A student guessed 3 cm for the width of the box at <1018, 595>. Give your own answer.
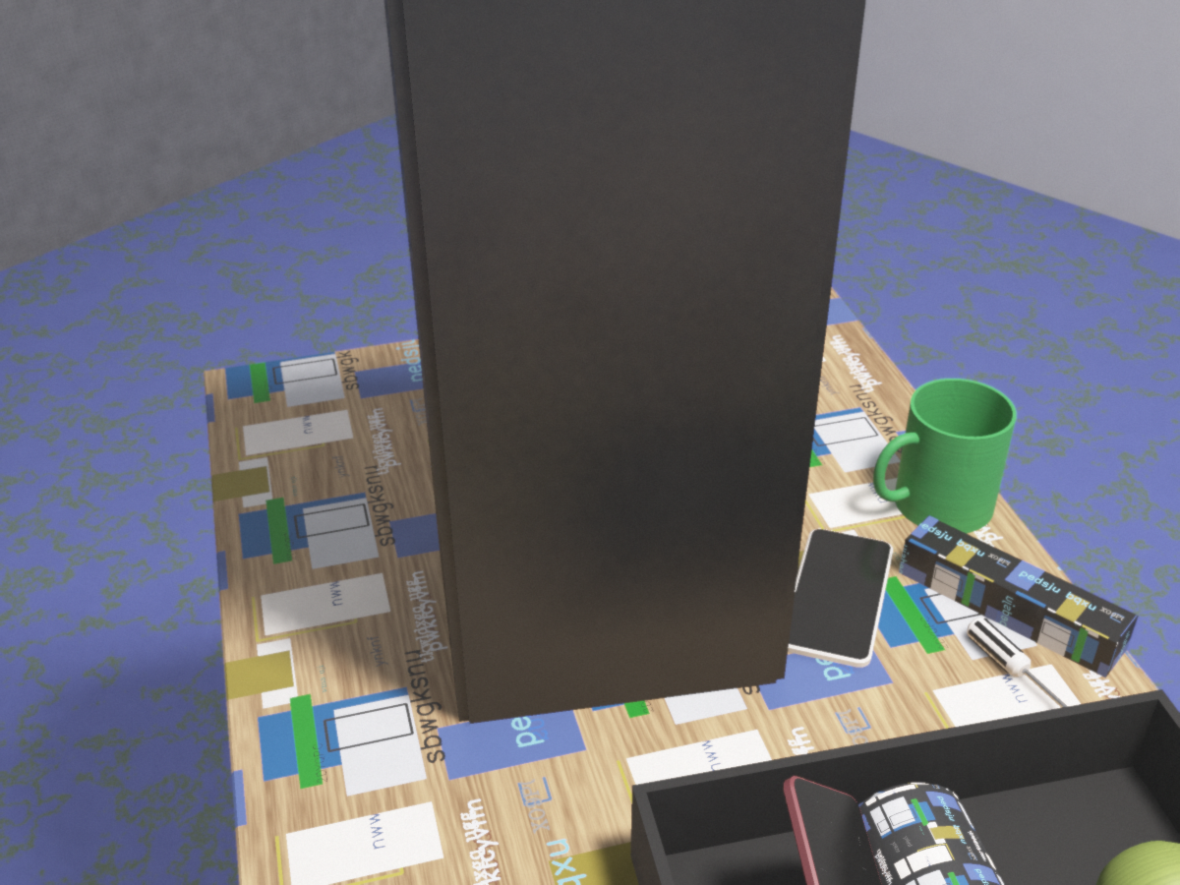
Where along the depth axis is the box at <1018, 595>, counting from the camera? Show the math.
Physical size ≈ 5.3 cm
Opposite edges: (1001, 623), (1030, 564)
Apparent size = √((1030 − 1001)² + (623 − 564)²) = 66 px
Focal length ≈ 1330 px
Distance = focal length × physical size ÷ apparent size = 1330 × 5.3 ÷ 66 = 106.8 cm
